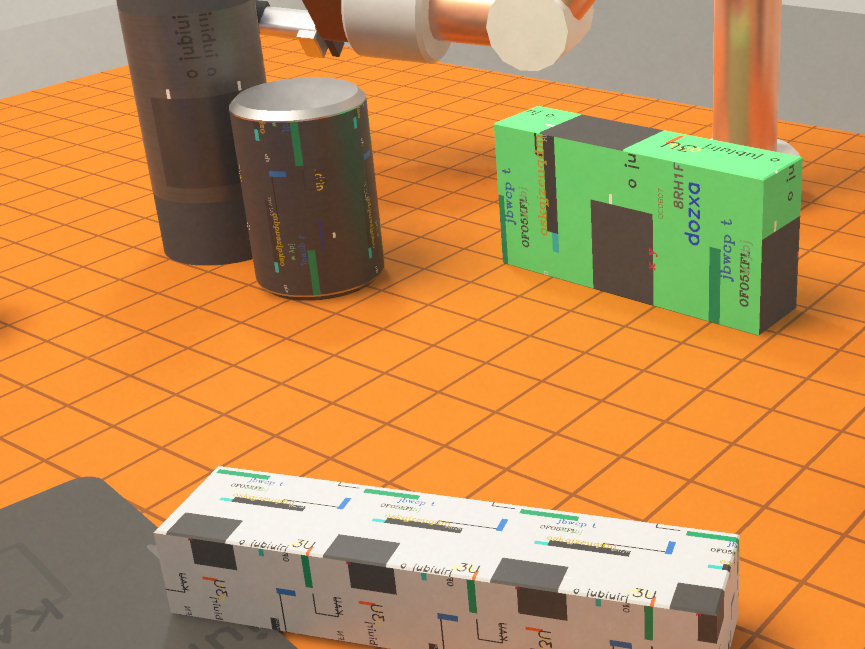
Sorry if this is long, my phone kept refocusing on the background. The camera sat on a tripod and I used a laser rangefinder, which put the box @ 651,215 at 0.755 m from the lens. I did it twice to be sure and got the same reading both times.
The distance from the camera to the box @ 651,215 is 0.755 m.
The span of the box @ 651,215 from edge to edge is 0.104 m.
